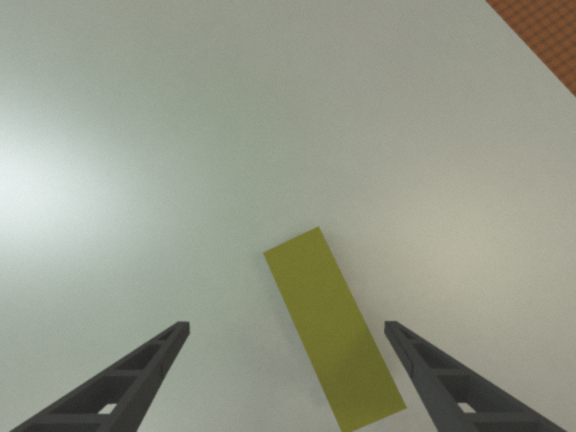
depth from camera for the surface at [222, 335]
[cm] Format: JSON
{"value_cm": 20}
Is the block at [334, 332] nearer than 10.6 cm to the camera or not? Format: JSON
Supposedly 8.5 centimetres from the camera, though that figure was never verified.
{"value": false}
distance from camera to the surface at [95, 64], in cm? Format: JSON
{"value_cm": 24.5}
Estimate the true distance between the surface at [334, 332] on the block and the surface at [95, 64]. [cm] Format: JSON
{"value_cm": 26.9}
